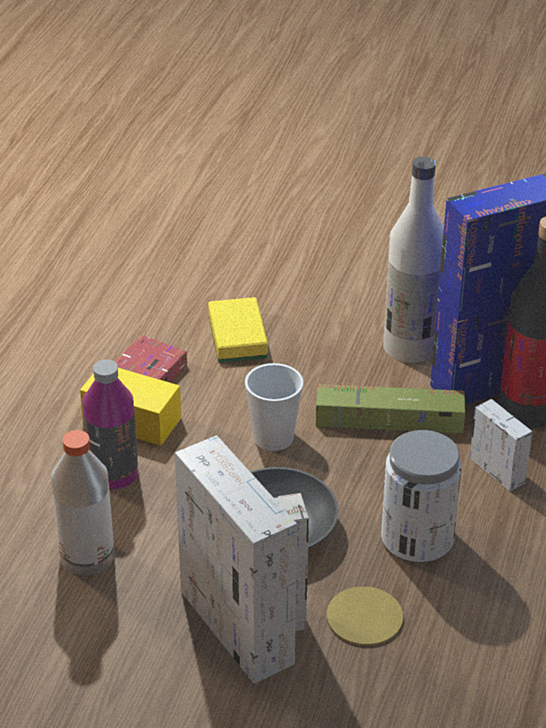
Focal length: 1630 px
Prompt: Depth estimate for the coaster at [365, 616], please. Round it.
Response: Approximately 188 centimetres.

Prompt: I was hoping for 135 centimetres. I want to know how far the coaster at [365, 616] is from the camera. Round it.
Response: Approximately 188 centimetres.

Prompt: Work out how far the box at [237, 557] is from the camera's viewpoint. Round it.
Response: Approximately 172 centimetres.

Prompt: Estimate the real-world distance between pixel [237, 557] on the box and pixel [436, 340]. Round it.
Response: Approximately 55 centimetres.

